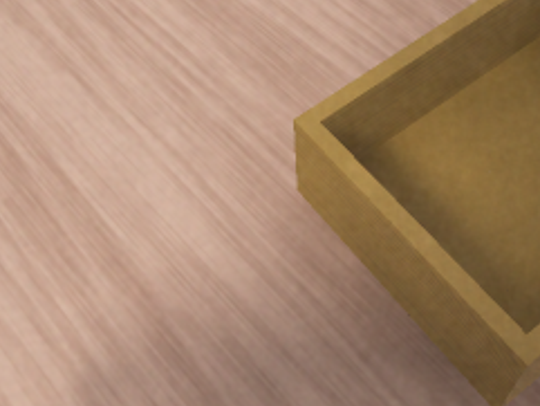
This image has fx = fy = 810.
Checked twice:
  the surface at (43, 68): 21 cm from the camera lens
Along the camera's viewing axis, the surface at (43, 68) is 21 cm out.
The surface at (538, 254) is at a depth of 17.4 cm.
